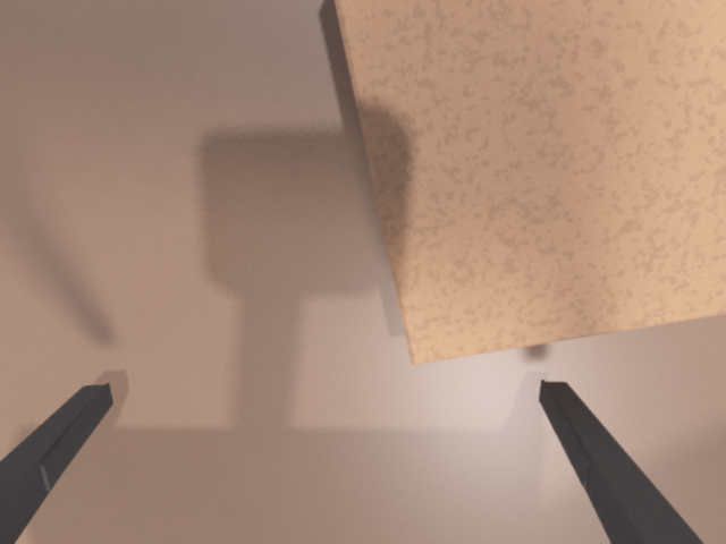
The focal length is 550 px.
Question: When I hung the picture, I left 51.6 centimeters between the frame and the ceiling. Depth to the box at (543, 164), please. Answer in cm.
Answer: 9.1 centimeters

